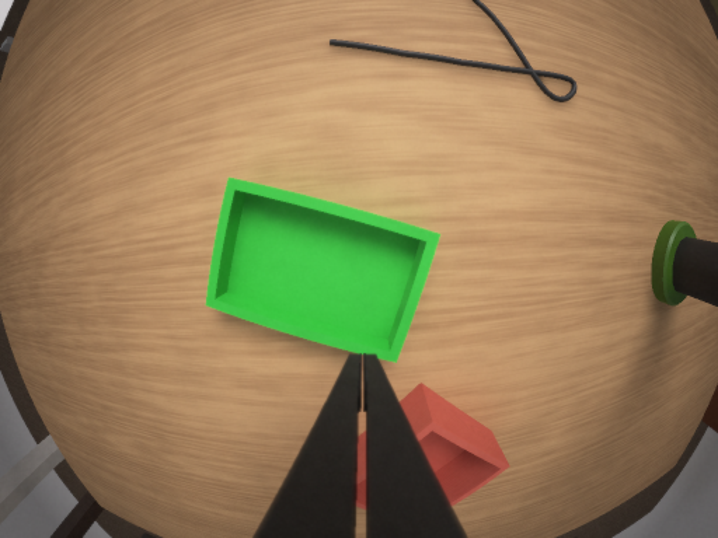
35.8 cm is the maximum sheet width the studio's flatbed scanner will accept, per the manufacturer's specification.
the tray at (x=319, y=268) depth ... 18.9 cm
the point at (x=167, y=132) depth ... 17.4 cm
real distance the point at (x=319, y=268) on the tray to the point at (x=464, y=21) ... 21.8 cm
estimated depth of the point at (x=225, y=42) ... 16 cm
